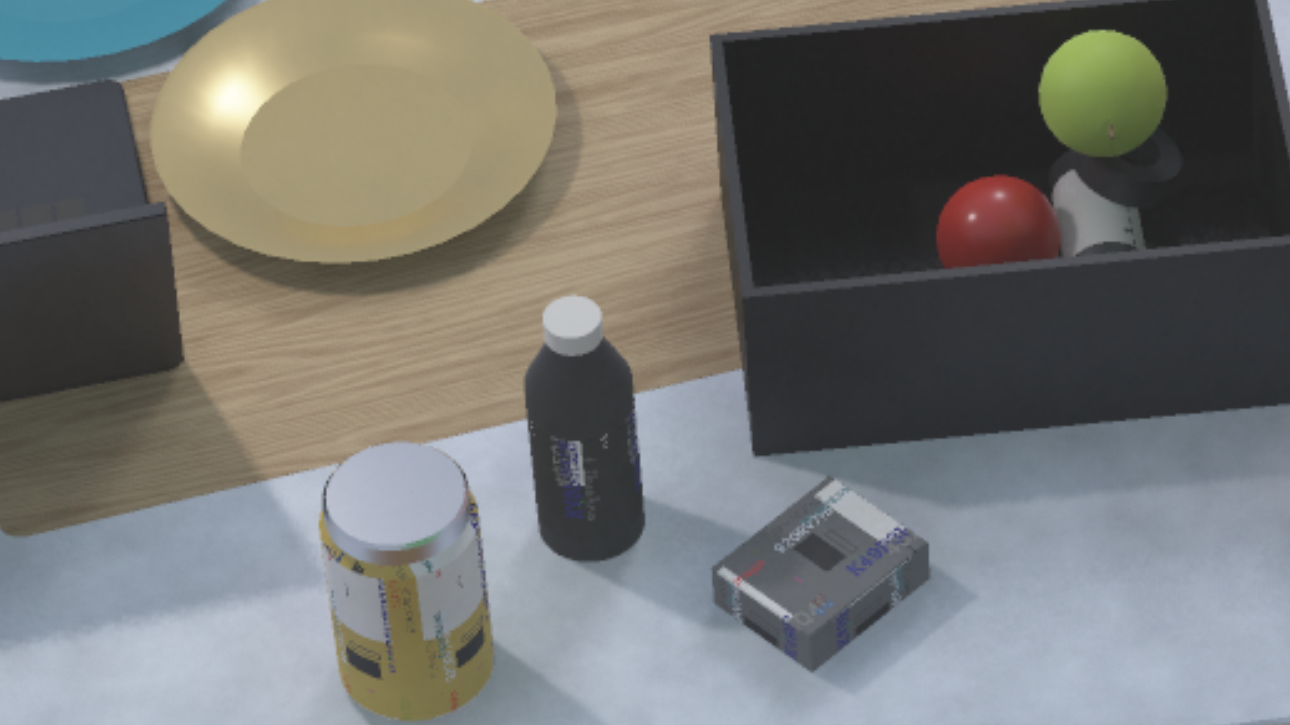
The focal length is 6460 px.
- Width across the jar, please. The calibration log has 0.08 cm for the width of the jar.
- Roughly 0.08 m. The 0.08 cm figure must have the wrong number or unit.
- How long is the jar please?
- 0.15 m
